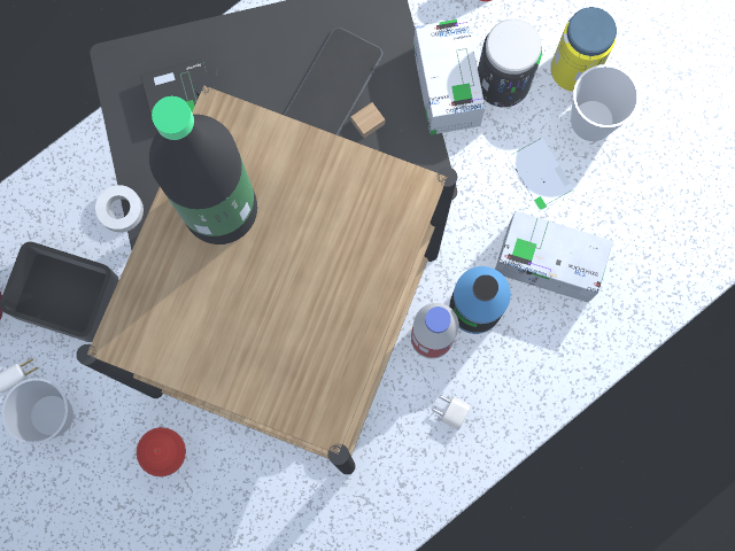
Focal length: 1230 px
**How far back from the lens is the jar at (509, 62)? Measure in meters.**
1.53 meters

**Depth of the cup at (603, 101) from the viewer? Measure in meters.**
1.66 meters

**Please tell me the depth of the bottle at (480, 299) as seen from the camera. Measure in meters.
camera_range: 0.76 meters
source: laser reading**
0.76 meters

